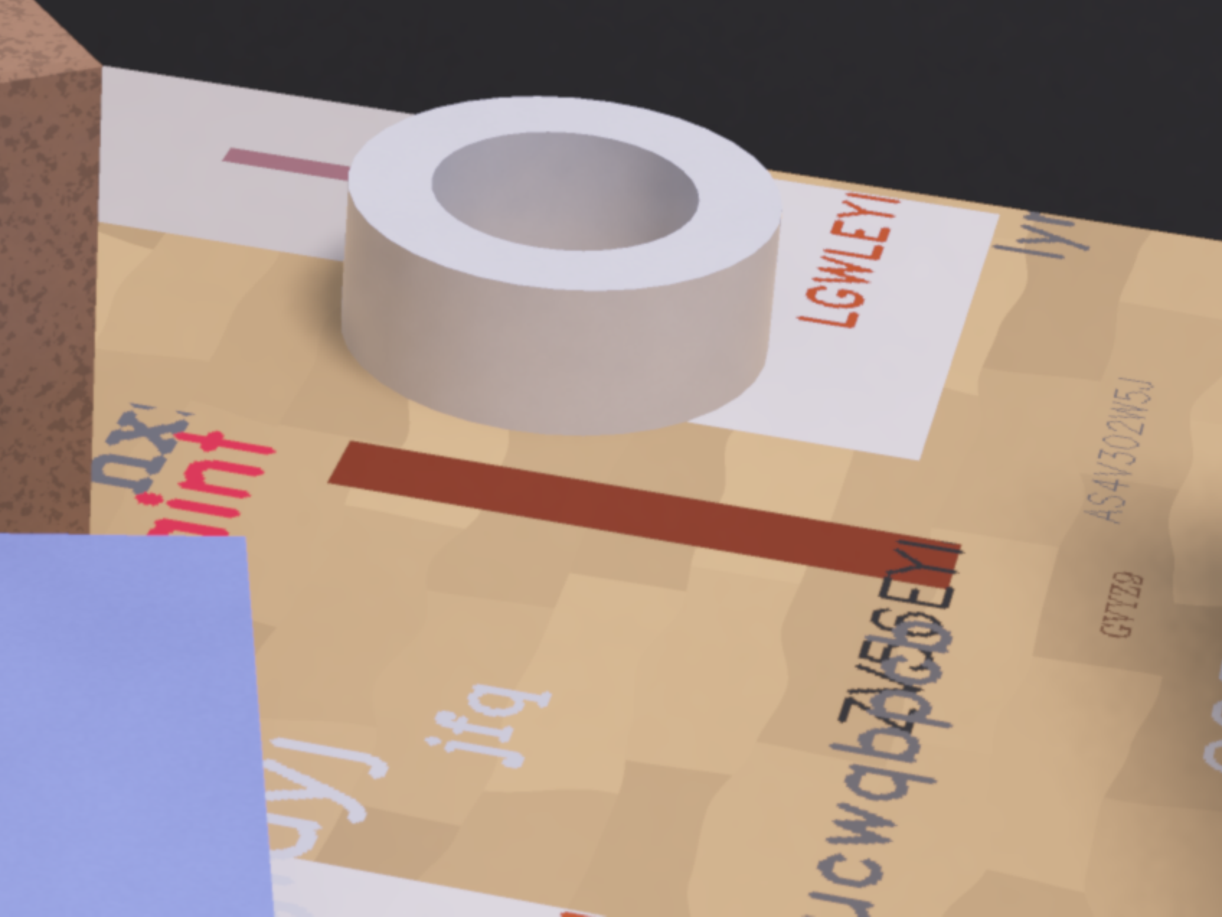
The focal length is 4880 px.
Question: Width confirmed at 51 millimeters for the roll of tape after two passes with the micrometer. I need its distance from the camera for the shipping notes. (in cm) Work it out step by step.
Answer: Real span = 5.1 cm (as stated)
Edges: (345, 248), (775, 284)
Span in pixels = √((775 - 345)² + (284 - 248)²) = 432 px
Depth = focal length × real span / span in pixels = 4880 × 5.1 / 432 = 57.6 cm
